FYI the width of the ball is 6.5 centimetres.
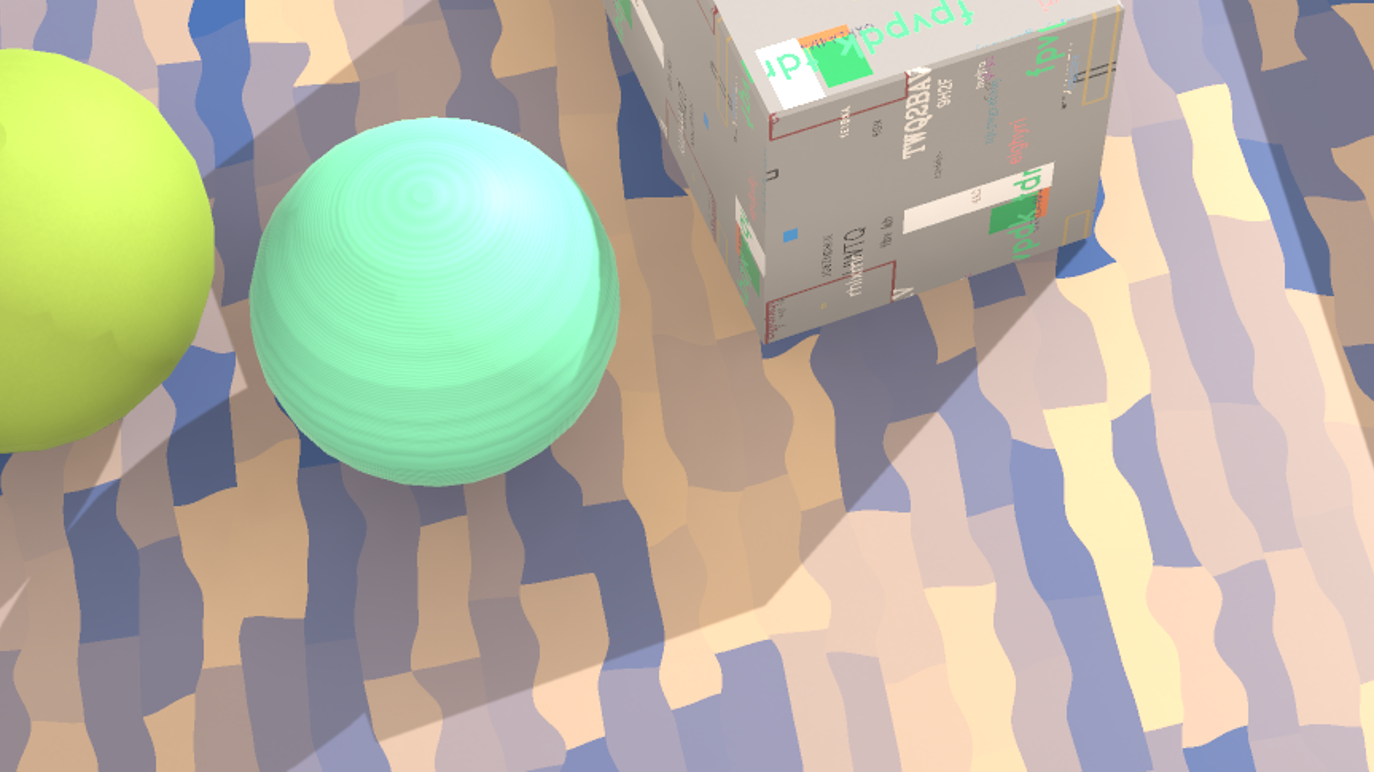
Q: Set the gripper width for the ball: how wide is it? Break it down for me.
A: True span: about 6.5 cm (given)
No estimate is needed, so the answer is 6.5 cm.
